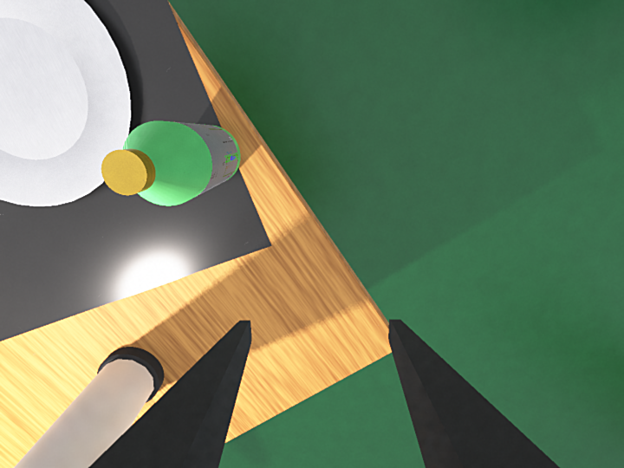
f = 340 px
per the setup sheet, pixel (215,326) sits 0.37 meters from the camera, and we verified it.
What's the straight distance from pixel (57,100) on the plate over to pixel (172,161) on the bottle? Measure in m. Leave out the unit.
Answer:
0.199
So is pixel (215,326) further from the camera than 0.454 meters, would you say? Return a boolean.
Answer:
false
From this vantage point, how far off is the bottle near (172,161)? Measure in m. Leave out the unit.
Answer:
0.193
